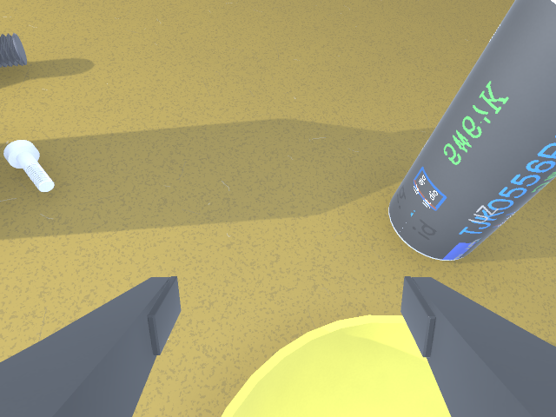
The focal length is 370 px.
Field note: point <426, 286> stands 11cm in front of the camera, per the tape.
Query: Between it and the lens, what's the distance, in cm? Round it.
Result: 11cm
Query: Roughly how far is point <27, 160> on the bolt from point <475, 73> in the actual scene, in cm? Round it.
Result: 21cm
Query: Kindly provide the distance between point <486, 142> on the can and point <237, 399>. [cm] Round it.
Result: 13cm
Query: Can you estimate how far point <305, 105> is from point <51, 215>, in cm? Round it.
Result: 17cm
